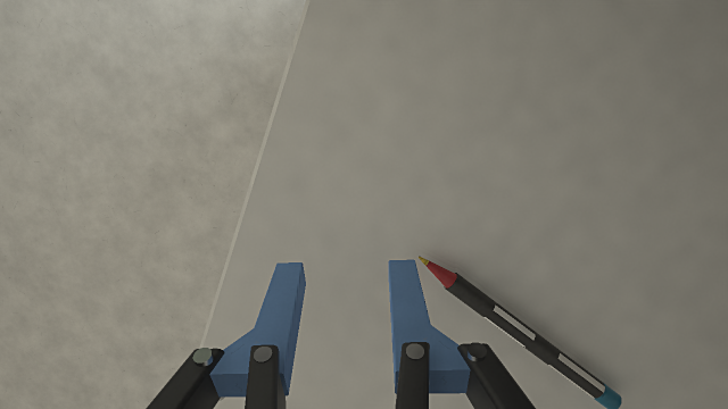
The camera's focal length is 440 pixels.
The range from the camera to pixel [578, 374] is 7.7 inches.
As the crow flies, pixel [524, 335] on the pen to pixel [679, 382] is 3.2 inches.
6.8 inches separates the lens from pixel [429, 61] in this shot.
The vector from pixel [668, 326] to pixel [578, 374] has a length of 1.8 inches.
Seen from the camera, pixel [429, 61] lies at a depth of 6.8 inches.
